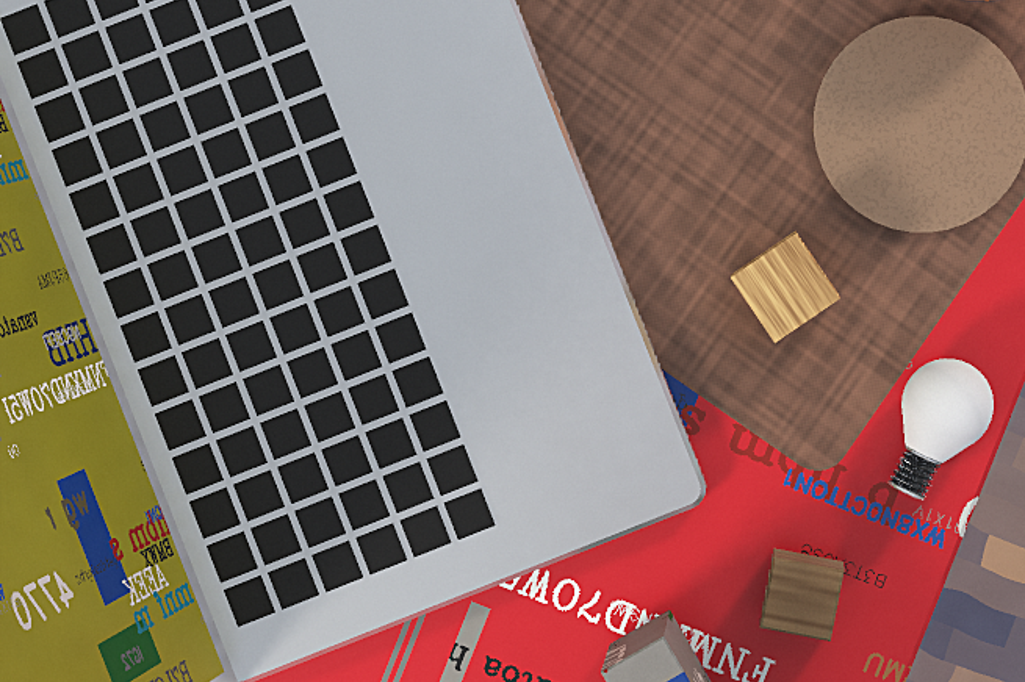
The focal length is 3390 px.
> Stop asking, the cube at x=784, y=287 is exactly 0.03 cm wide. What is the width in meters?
It looks closer to 0.03 metres, so I'd double-check that 0.03 cm.
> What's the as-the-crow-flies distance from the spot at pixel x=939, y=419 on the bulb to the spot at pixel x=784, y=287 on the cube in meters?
Approximately 0.08 metres
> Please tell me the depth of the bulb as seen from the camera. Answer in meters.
Approximately 1.34 metres
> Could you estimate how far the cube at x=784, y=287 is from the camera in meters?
Approximately 1.35 metres
